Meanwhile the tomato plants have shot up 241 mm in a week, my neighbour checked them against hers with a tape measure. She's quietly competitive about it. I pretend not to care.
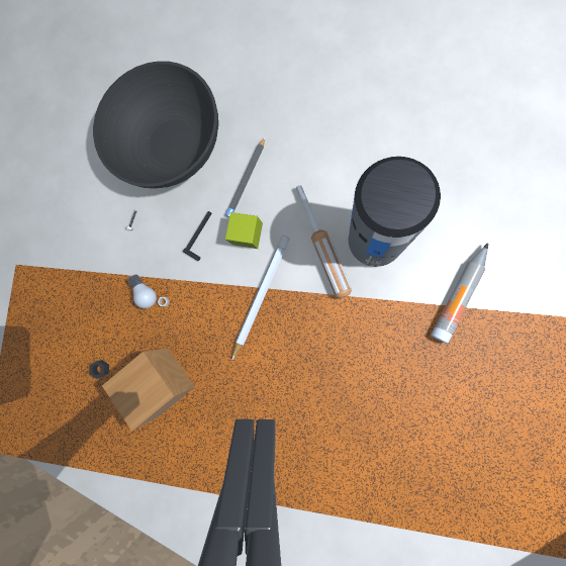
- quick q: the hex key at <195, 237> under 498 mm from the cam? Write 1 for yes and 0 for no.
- 1
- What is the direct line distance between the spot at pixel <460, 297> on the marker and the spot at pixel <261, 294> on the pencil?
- 183 mm
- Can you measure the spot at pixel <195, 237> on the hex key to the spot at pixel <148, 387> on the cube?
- 155 mm
